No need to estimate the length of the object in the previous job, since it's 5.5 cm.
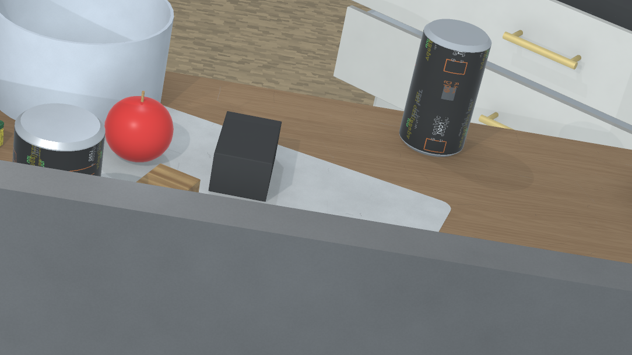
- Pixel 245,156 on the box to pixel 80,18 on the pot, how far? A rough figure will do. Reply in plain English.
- Roughly 28 cm.
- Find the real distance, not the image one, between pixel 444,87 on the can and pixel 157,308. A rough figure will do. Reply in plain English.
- About 73 cm.
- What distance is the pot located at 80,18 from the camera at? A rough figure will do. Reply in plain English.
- Approximately 126 cm.
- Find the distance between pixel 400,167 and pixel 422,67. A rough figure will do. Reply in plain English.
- Straight line: 10 cm.
